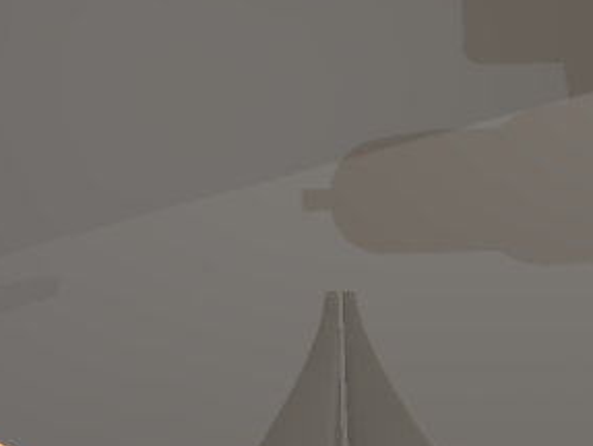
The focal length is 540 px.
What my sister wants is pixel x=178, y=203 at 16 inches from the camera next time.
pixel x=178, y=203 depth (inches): 8.7
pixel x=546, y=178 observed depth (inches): 8.3
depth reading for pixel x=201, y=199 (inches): 8.7
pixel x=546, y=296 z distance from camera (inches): 8.9
